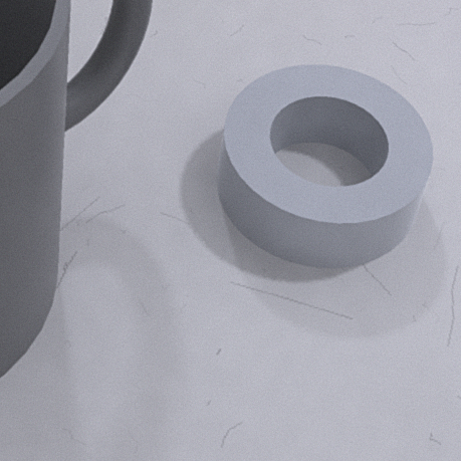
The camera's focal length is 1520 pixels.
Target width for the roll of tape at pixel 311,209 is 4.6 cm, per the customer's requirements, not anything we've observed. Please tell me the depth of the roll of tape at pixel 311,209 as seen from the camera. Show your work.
Actual size ≈ 5.4 cm
Edges: (222, 141), (423, 191)
Size in the image = √((423 - 222)² + (191 - 141)²) = 207 px
Depth = focal length × actual size / size in the image = 1520 × 5.4 / 207 = 39.7 cm
